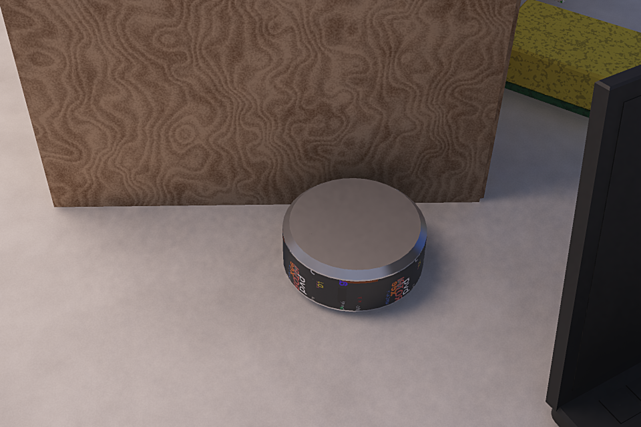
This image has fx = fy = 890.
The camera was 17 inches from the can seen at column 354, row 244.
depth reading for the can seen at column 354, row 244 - 17 inches
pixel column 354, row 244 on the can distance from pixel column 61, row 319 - 6 inches
